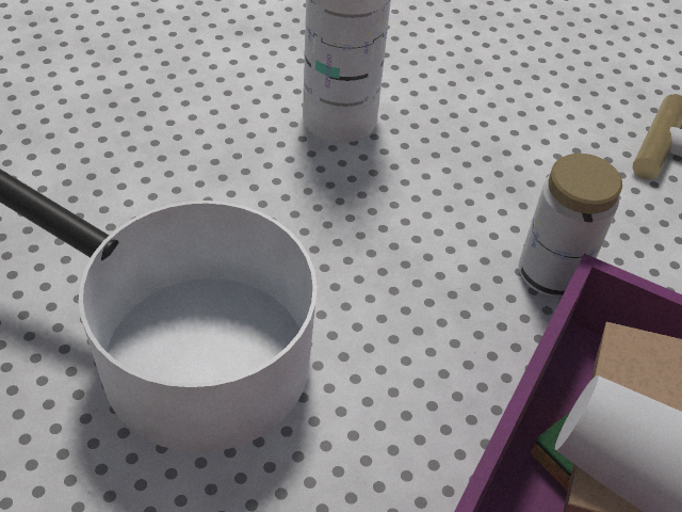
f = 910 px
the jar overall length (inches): 5
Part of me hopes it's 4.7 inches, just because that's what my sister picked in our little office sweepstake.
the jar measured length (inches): 5
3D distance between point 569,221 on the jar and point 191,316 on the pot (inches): 12.4
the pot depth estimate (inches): 29.7
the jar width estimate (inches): 2.3
